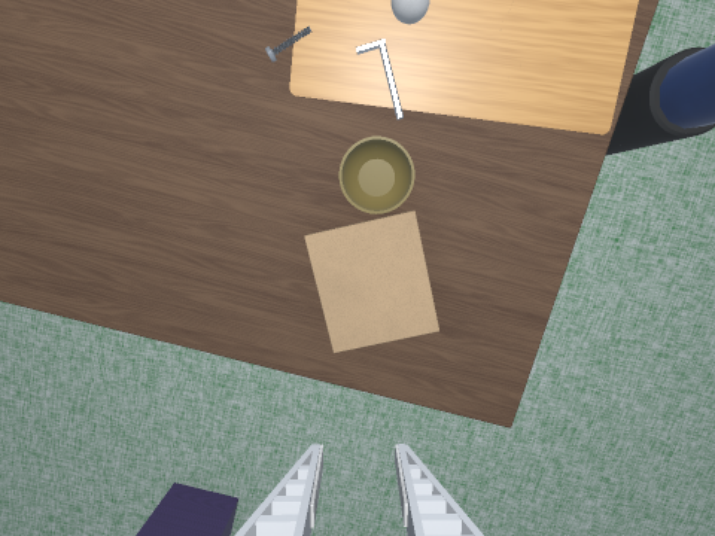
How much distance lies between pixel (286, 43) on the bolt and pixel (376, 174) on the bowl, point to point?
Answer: 16.9 cm.
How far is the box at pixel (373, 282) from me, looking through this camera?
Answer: 42.8 cm.
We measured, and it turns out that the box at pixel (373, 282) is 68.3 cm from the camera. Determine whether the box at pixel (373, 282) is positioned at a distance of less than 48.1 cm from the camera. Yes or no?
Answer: No.
